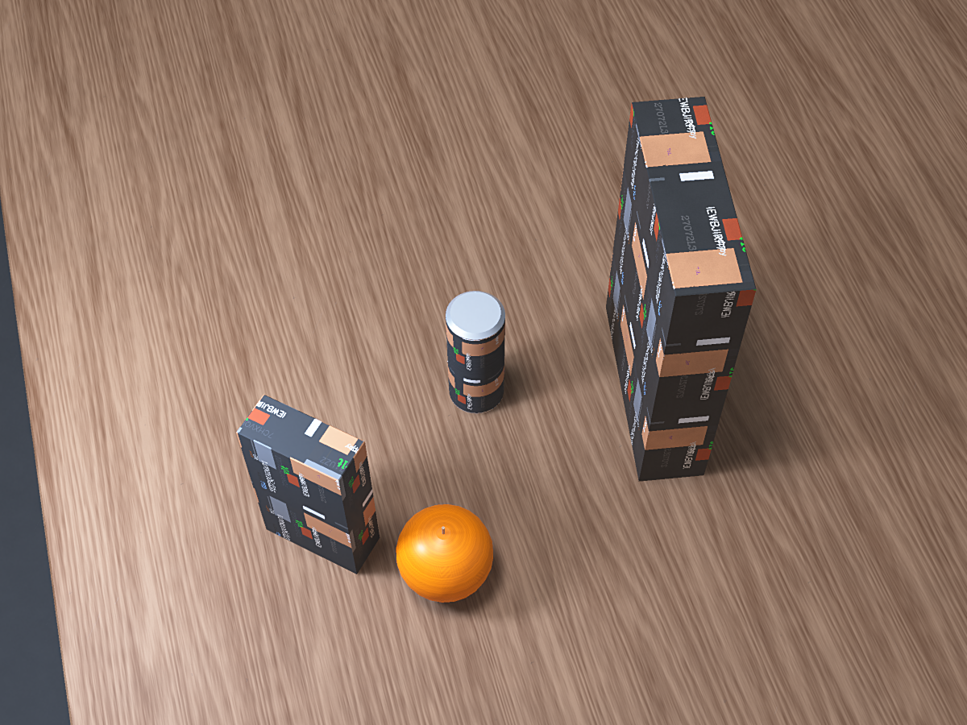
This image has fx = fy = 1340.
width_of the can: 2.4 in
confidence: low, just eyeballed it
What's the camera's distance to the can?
47 in

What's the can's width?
2 in

